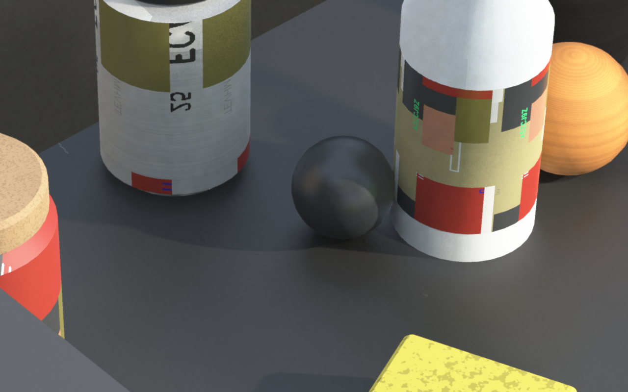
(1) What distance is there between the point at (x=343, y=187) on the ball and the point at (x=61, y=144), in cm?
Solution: 14.3cm
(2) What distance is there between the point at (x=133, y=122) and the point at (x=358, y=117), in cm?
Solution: 11.9cm
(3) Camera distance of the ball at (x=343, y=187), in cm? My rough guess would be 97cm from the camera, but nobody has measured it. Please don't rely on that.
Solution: 102.4cm
